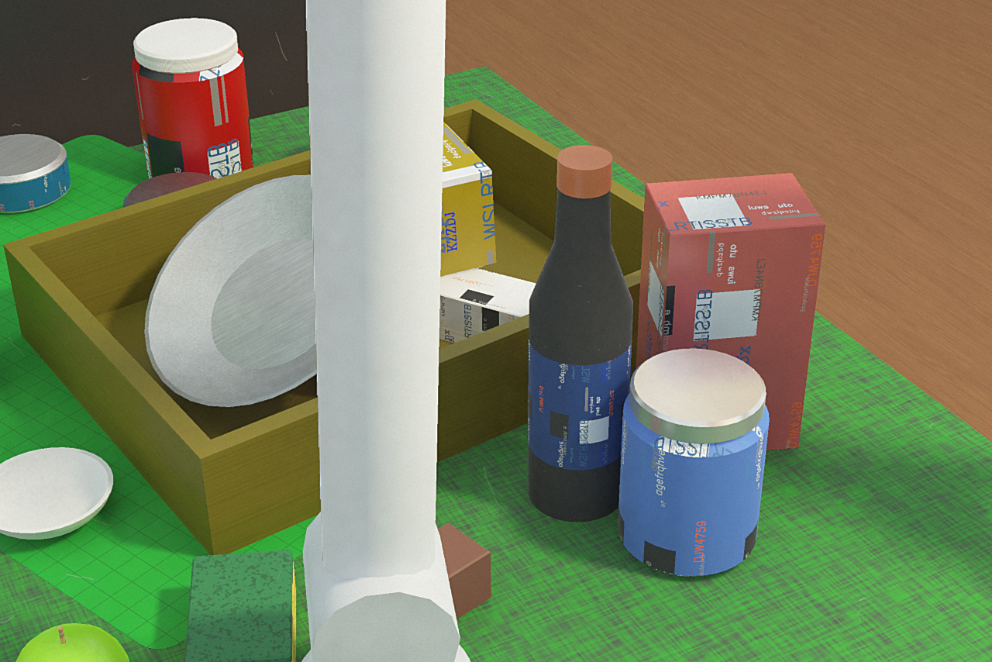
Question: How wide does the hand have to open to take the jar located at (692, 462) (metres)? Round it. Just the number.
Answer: 0.08

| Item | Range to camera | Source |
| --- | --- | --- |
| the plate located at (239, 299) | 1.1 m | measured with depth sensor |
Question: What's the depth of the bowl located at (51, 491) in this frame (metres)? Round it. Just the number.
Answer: 0.99

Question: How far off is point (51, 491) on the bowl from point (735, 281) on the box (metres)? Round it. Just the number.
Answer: 0.44

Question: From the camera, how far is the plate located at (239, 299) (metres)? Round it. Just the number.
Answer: 1.1

